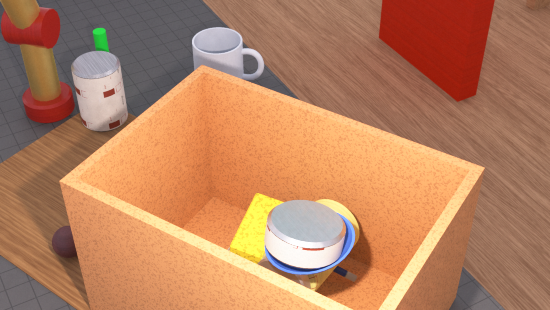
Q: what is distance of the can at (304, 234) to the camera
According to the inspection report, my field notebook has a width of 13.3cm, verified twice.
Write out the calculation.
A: Physical size ≈ 8.2 cm
Endpoints: (265, 229), (344, 240)
Apparent size = √((344 − 265)² + (240 − 229)²) = 80 px
Focal length ≈ 790 px
Depth = focal length × physical size / apparent size = 790 × 8.2 / 80 = 81.0 cm
